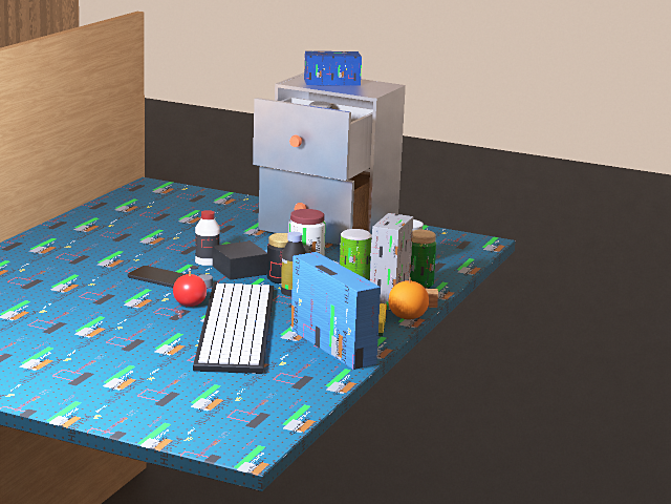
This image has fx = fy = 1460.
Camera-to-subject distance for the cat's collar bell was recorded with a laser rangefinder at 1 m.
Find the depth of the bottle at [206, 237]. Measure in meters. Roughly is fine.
Approx. 3.2 m.
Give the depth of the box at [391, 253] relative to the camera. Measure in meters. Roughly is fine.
Approx. 3 m.
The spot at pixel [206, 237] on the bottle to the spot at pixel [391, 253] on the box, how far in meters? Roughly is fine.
Approx. 0.5 m.
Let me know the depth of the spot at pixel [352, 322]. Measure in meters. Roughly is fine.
Approx. 2.7 m.
